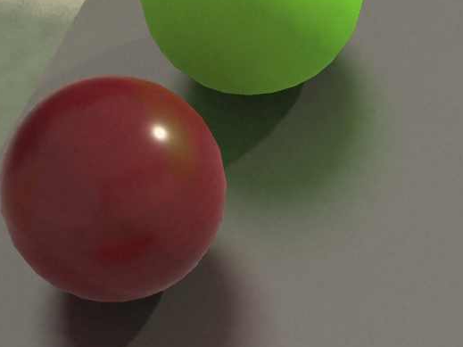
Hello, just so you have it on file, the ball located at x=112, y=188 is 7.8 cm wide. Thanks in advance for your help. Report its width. 7.8 cm.
